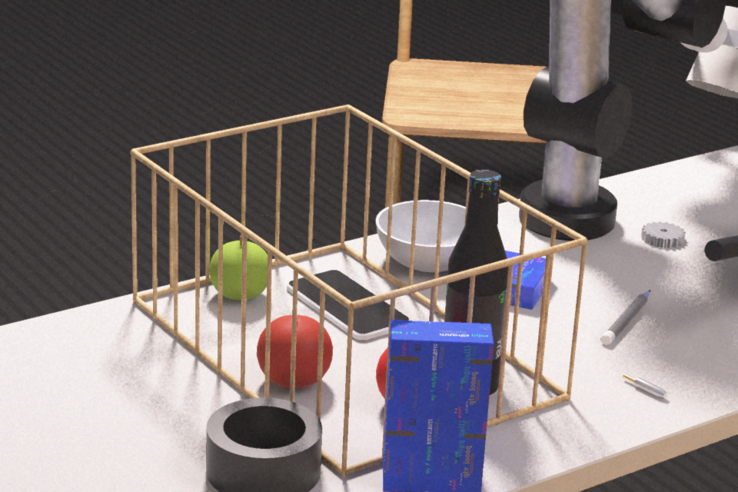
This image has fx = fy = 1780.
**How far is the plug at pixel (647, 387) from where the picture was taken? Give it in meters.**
The camera sees the plug at pixel (647, 387) at a depth of 1.82 meters.

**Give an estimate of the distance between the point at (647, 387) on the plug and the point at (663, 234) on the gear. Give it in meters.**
As the crow flies, the point at (647, 387) on the plug to the point at (663, 234) on the gear is 0.37 meters.

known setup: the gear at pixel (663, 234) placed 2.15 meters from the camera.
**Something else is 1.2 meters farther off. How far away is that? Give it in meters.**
It works out to 3.35 meters.

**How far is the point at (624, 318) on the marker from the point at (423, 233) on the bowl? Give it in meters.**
Straight-line distance, the point at (624, 318) on the marker to the point at (423, 233) on the bowl: 0.29 meters.

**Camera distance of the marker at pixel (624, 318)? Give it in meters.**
The camera sees the marker at pixel (624, 318) at a depth of 1.95 meters.

